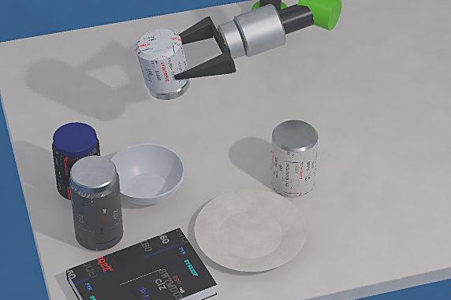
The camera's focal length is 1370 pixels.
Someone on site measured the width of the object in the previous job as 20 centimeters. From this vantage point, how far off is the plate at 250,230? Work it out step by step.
Real size ≈ 17.6 cm
Edge pixels: (195, 230), (306, 230)
Size in the image = 306 - 195 = 111 px
Distance = focal length * real size / size in the image = 1370 * 17.6 / 111 = 217.2 cm
